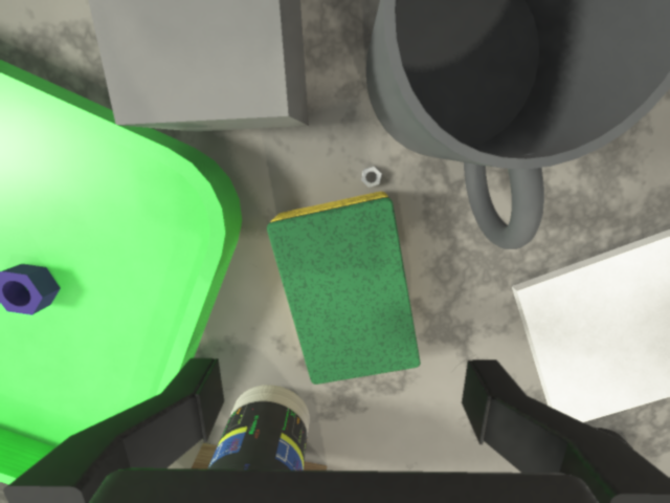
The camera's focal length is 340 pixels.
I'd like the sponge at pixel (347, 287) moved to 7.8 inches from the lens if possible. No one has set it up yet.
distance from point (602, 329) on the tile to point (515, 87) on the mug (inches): 5.9
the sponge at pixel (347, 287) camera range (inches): 6.9
